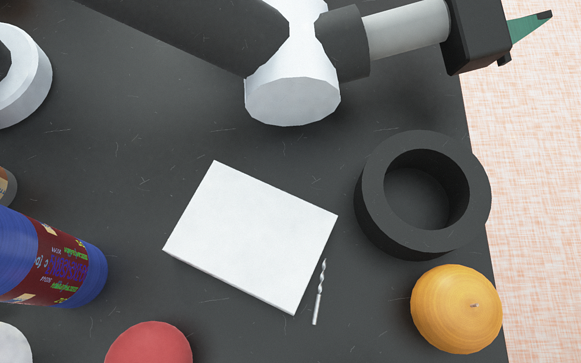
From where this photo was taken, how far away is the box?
14.2 inches
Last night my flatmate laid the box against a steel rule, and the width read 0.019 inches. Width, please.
Roughly 4.9 inches. The 0.019 inches figure must have the wrong number or unit.
